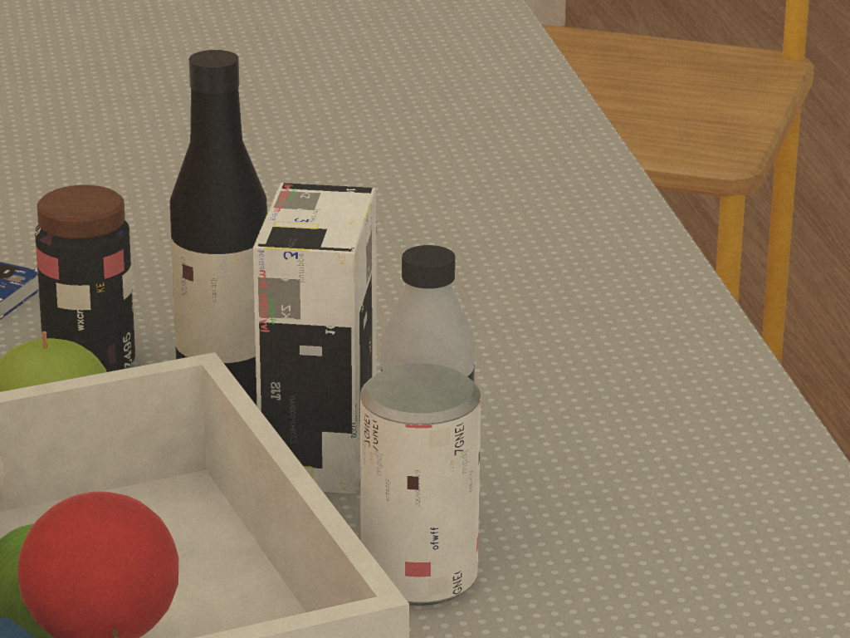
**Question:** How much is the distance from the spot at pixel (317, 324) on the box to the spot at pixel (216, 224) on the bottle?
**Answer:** Around 0.4 feet

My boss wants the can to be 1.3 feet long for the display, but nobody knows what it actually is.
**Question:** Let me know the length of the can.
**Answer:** Around 0.4 feet

